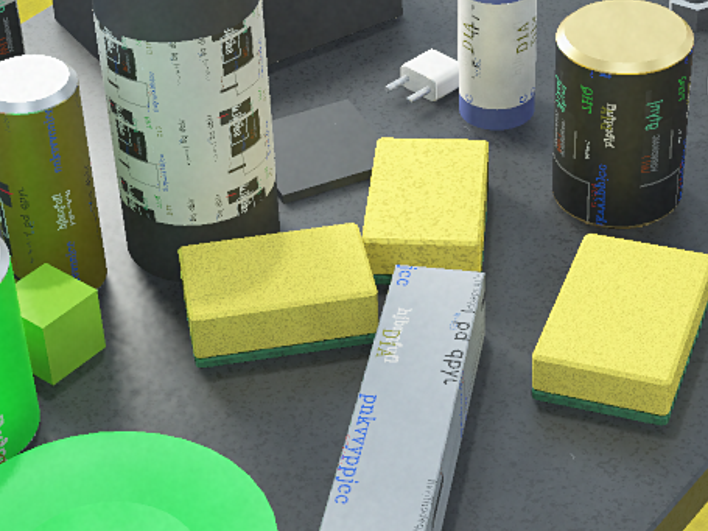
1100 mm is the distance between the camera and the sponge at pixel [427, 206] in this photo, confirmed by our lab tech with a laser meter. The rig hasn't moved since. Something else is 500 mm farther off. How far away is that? 1600 mm
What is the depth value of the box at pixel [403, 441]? about 932 mm
